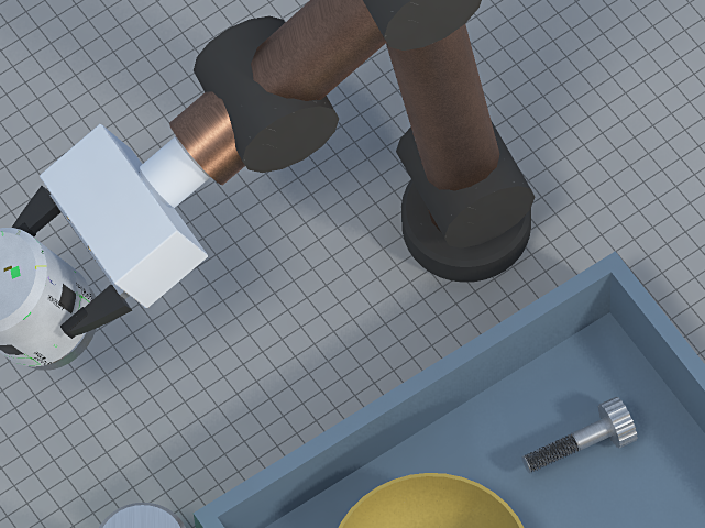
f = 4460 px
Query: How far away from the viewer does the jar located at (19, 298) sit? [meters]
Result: Around 3.34 m.
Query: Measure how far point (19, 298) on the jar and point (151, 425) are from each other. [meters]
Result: Around 0.28 m.
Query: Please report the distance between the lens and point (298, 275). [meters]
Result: Around 3.63 m.
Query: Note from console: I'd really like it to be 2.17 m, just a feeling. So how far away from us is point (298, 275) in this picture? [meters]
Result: Around 3.63 m.
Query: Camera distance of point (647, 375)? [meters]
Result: Around 3.58 m.
